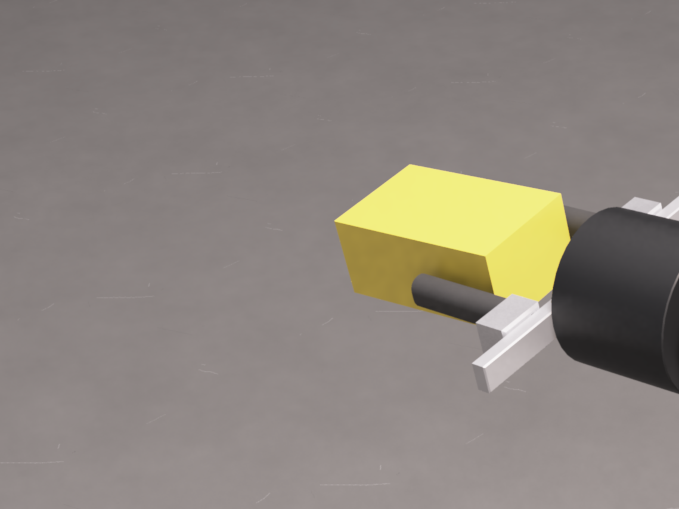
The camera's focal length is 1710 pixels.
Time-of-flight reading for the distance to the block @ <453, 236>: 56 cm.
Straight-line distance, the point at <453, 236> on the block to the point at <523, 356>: 5.8 cm.
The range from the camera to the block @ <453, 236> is 56 cm.
